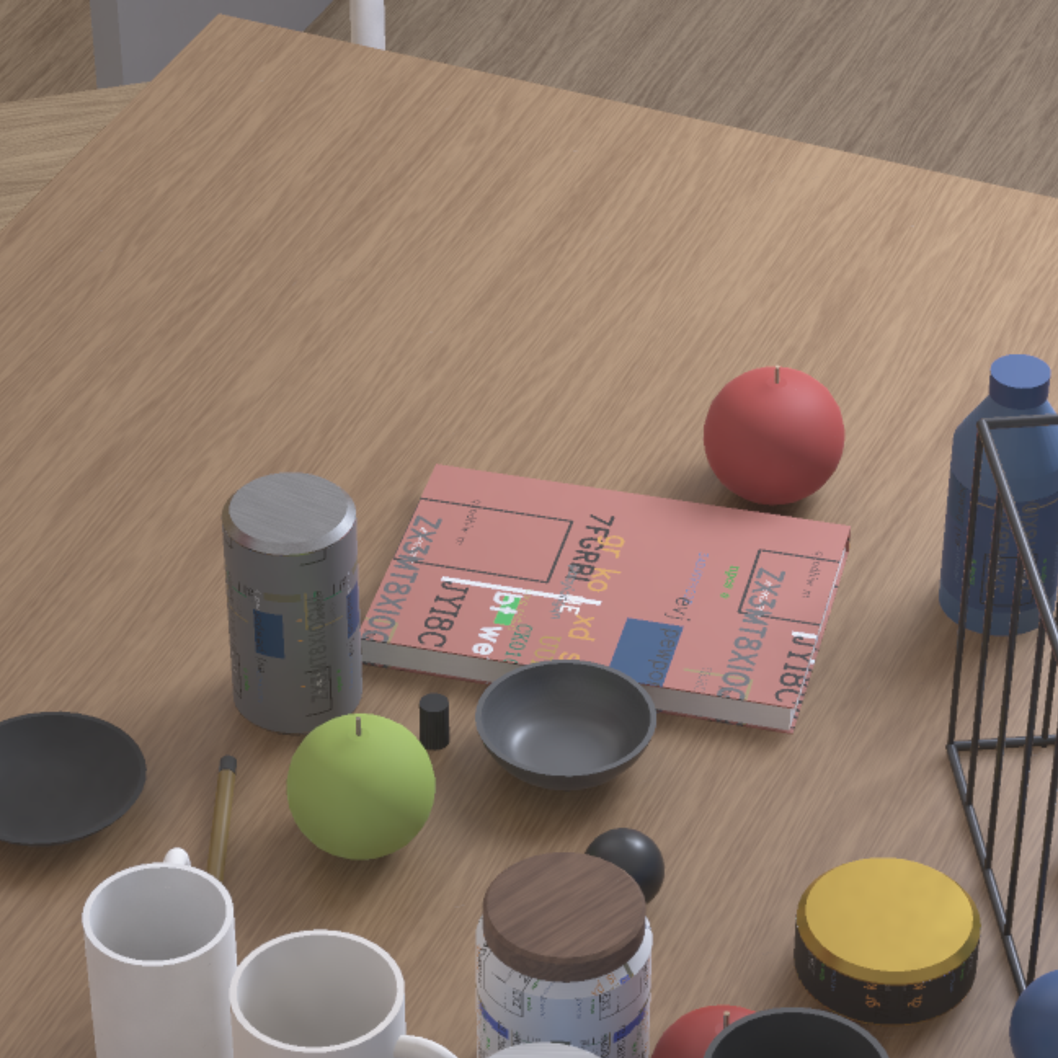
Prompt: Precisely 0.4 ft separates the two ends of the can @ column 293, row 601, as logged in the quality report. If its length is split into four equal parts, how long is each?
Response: 0.1 ft

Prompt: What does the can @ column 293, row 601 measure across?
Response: 0.2 ft

